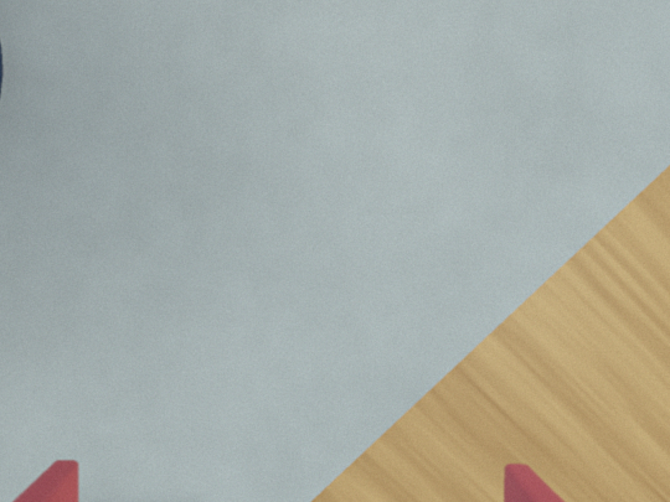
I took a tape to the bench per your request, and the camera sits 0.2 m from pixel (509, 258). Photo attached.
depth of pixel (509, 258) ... 0.2 m.
